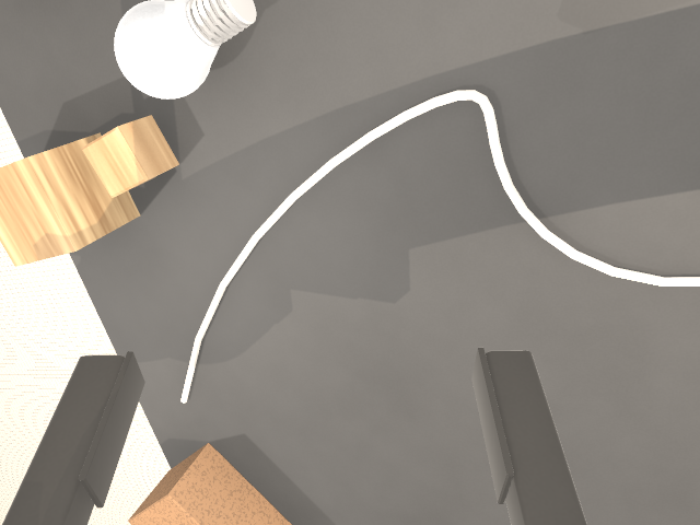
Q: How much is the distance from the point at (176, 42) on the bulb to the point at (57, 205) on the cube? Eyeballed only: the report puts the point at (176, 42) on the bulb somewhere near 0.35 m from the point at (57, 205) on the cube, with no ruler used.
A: roughly 0.09 m
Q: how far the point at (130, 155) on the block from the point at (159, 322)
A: roughly 0.1 m
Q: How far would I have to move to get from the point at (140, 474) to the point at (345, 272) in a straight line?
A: roughly 1.61 m
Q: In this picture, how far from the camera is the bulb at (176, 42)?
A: roughly 0.19 m
